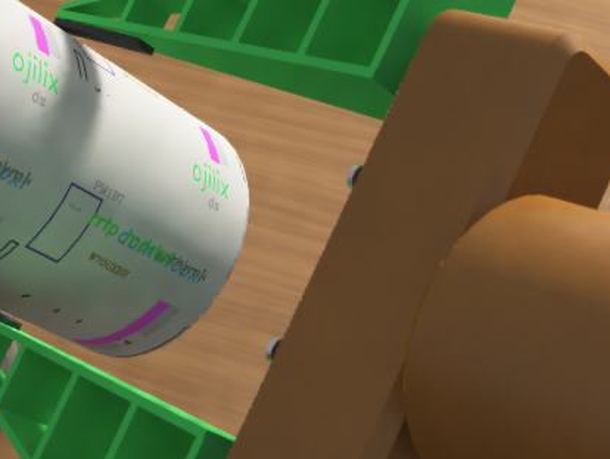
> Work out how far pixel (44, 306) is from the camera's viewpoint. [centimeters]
About 36 centimetres from the camera.
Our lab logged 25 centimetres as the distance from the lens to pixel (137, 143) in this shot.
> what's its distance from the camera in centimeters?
25 centimetres.
